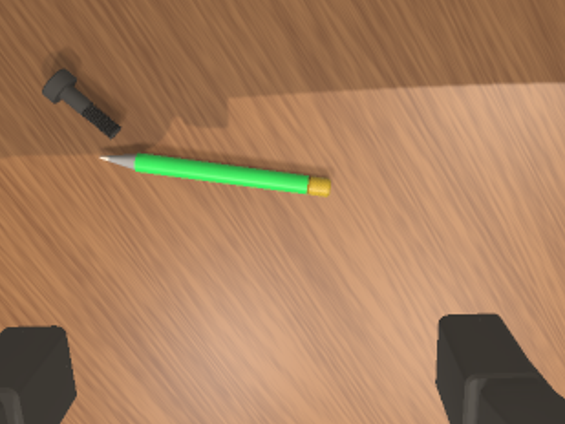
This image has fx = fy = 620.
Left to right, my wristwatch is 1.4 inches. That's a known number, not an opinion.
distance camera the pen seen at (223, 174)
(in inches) 11.3 inches.
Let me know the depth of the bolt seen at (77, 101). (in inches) 11 inches.
